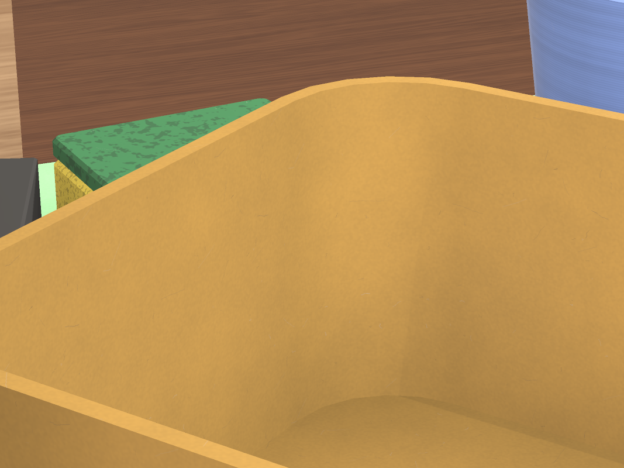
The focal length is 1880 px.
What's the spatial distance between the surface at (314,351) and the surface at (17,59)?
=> Around 297.3 centimetres
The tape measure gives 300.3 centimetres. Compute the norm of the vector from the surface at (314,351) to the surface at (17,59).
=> 300.3 centimetres
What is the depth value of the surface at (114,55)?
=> Around 338.5 centimetres
